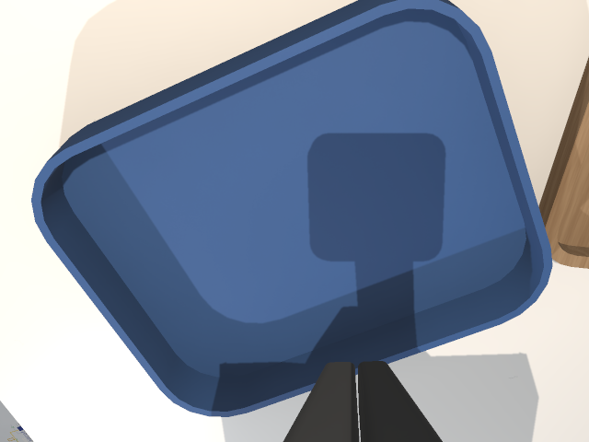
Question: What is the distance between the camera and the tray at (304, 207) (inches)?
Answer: 10.7 inches from the camera.

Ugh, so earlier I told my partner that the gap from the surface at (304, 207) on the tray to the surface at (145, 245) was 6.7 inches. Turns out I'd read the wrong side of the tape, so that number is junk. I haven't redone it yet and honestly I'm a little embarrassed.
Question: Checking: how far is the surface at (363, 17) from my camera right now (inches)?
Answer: Looks like 8.3 inches.

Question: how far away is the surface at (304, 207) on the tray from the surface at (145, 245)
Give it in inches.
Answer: Roughly 2.9 inches in a straight line.

